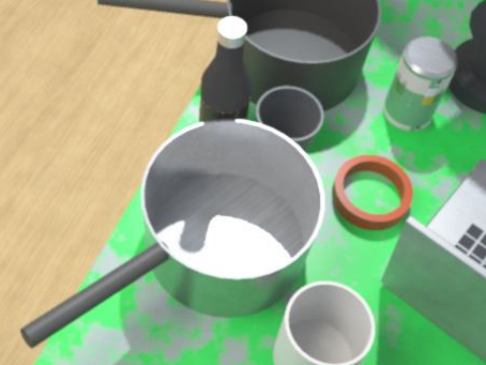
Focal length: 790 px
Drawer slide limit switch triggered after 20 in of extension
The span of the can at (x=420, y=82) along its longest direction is 5 in.
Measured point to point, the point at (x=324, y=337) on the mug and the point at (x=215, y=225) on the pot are 7 in apart.
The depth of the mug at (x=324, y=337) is 35 in.
